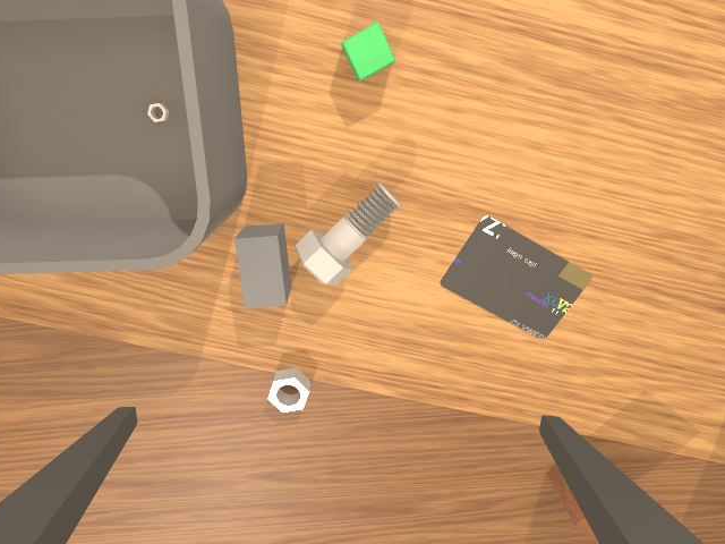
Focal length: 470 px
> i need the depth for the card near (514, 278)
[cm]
31.3 cm, roughly.
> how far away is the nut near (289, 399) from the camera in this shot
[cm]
It's about 33 cm away.
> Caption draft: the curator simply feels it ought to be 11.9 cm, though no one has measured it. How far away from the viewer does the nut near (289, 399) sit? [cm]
33 cm or so.
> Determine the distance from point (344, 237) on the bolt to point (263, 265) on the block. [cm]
5 cm or so.
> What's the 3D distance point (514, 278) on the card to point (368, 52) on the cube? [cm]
Roughly 16.7 cm.
